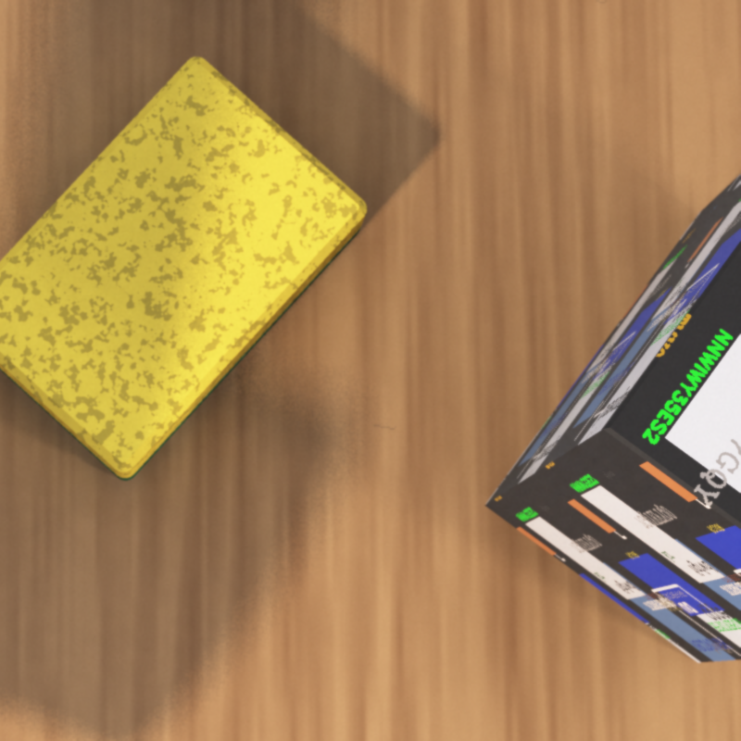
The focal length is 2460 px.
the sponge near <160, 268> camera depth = 581mm
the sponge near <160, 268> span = 88mm
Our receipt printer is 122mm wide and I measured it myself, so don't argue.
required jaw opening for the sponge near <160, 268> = 58mm
